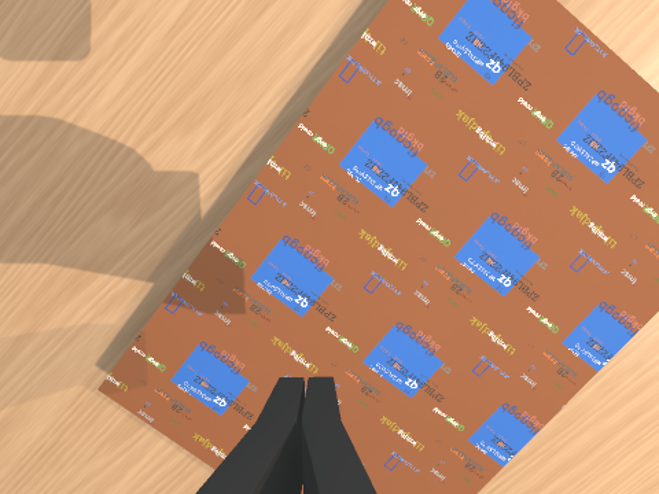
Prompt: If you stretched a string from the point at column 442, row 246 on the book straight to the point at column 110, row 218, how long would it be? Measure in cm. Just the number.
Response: 12.3

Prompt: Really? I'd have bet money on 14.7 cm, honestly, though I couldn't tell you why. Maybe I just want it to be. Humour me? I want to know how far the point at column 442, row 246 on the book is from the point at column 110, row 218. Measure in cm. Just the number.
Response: 12.3

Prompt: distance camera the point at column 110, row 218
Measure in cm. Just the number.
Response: 20.3

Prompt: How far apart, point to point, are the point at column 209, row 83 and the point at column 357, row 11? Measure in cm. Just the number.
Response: 5.7

